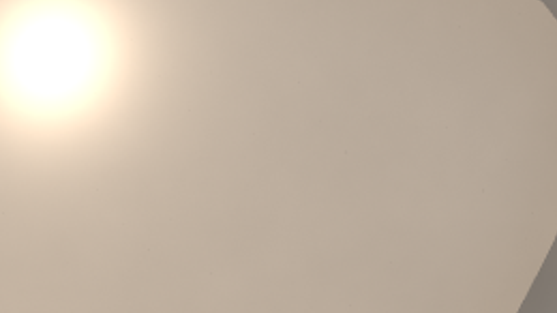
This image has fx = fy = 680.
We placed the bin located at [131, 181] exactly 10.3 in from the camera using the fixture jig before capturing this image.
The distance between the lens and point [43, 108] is 9.8 in.
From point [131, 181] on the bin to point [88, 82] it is 1.7 in.
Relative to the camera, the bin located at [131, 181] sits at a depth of 10.3 in.
